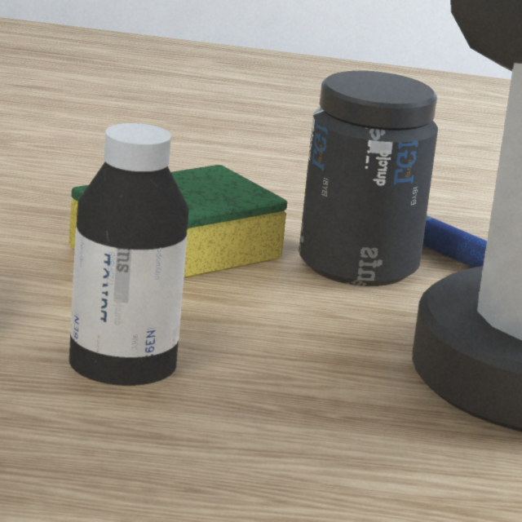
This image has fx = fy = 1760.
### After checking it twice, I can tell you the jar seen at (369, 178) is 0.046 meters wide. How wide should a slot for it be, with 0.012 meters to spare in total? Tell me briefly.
That comes to 0.058 meters.

